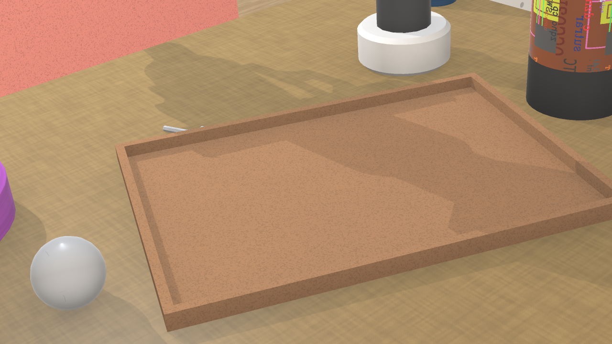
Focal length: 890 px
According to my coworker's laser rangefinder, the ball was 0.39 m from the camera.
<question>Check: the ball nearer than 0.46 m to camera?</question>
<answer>yes</answer>
